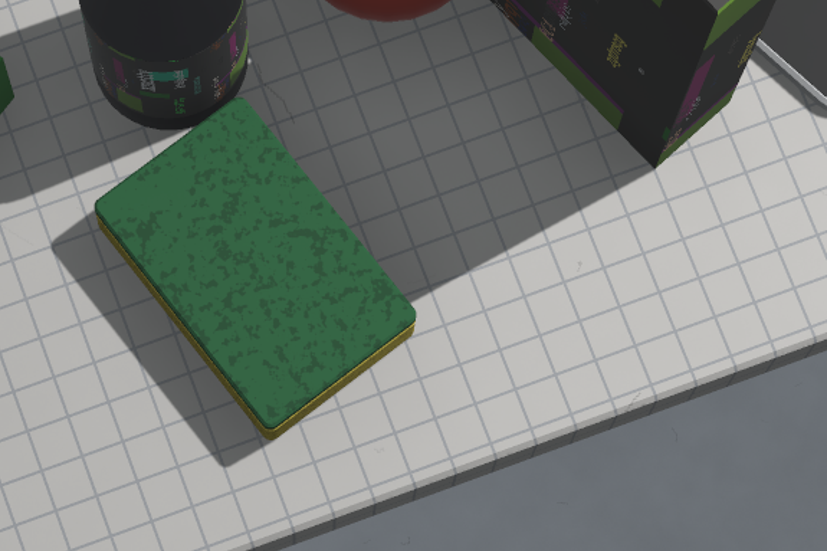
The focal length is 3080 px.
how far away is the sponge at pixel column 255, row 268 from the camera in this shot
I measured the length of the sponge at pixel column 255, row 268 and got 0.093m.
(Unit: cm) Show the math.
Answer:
True size ≈ 9.3 cm (from the question)
Endpoints: (164, 150), (347, 383)
Size in the image = √((347 - 164)² + (383 - 150)²) = 296 px
Depth = focal length × true size / size in the image = 3080 × 9.3 / 296 = 96.8 cm
